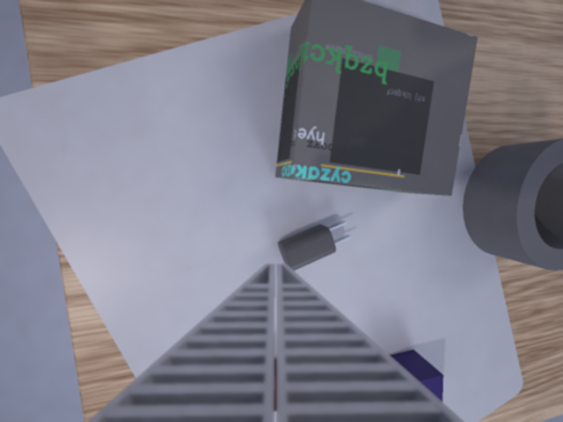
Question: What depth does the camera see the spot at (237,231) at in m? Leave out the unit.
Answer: 0.207

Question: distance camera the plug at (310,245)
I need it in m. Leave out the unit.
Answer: 0.199

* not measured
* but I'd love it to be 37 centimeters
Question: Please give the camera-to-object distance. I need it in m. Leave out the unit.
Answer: 0.199

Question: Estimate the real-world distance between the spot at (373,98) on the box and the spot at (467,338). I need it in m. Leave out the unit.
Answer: 0.27

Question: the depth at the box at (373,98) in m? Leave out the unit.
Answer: 0.172

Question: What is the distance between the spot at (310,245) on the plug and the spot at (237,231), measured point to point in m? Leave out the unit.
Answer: 0.058

